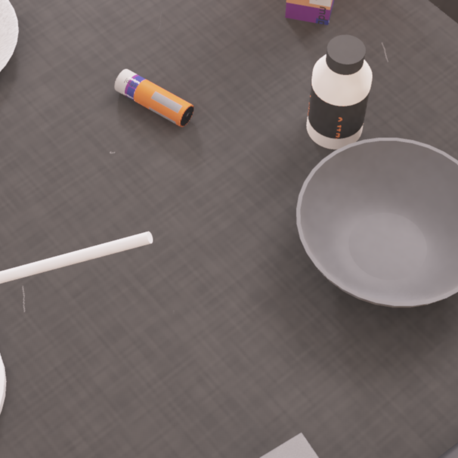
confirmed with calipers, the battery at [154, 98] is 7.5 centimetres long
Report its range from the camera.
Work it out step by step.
Actual span ≈ 7.5 cm (your figure)
Edge pixels: (117, 77), (190, 117)
Span in pixels = sqrt((190 - 117)^2 + (117 - 77)^2) = 83 px
Focal length ≈ 1050 px
Depth = focal length * actual span / span in pixels = 1050 * 7.5 / 83 = 94.9 cm
